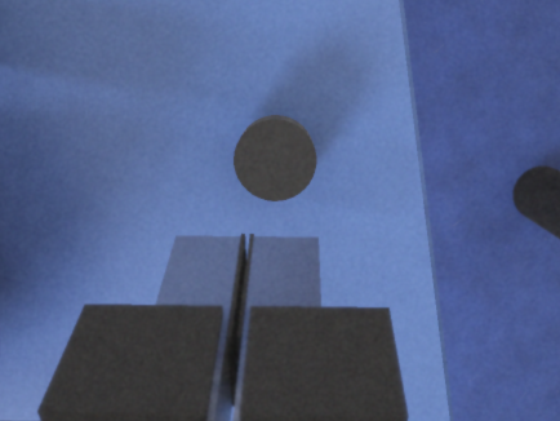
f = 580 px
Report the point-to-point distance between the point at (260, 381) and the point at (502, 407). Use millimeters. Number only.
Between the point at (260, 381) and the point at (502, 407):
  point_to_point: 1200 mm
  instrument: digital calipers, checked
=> 1200
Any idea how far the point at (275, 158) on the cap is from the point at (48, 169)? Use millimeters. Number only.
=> 95
